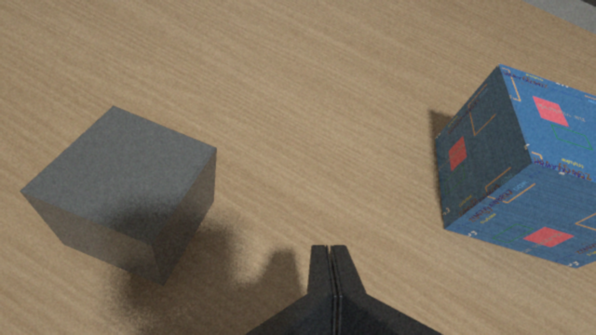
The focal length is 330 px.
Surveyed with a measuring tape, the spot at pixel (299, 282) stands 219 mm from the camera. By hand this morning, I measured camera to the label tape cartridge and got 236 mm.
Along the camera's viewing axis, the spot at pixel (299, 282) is 219 mm out.
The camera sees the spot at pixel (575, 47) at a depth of 577 mm.
